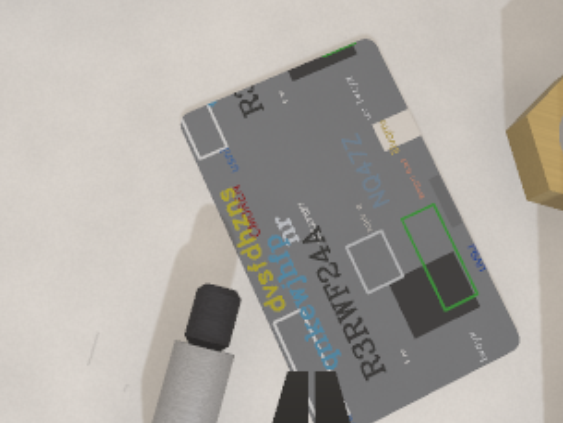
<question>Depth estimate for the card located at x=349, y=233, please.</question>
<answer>about 218 millimetres</answer>
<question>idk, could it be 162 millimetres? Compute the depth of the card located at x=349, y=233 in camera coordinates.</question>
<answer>about 218 millimetres</answer>
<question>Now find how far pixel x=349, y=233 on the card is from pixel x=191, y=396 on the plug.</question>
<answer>about 54 millimetres</answer>
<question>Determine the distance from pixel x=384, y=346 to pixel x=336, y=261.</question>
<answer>about 23 millimetres</answer>
